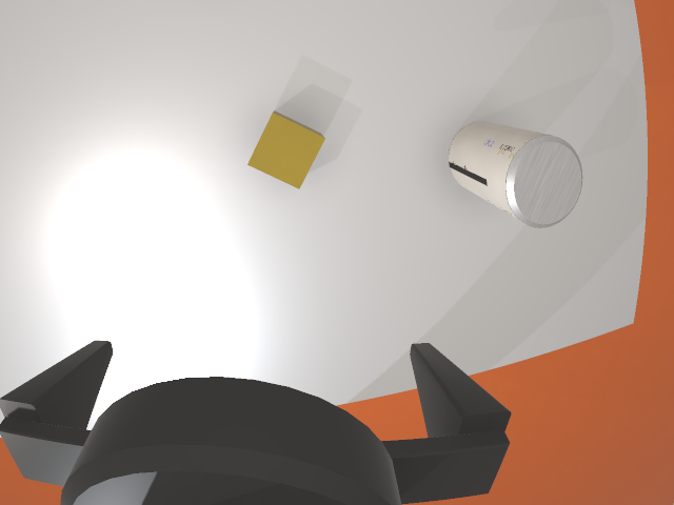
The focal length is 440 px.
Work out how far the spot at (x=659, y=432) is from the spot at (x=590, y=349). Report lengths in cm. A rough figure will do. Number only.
95
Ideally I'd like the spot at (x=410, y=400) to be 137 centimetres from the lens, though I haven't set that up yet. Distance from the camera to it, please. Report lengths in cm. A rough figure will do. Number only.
138
